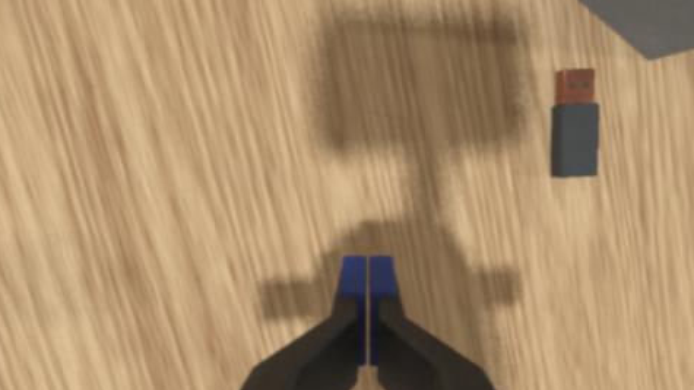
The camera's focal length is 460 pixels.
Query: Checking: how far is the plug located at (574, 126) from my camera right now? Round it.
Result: Approx. 0.16 m
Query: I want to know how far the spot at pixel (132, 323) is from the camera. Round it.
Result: Approx. 0.16 m
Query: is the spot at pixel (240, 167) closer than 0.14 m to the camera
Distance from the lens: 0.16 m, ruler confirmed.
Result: No
